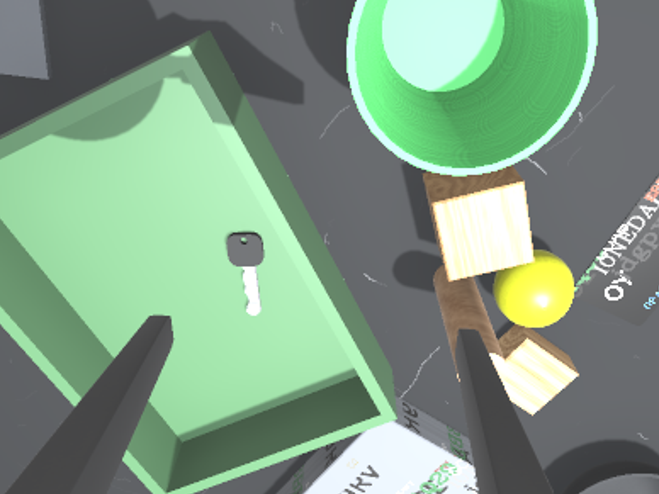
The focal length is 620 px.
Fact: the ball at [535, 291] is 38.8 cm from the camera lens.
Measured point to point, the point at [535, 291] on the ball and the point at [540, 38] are 15.4 cm apart.
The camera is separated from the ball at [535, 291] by 38.8 cm.
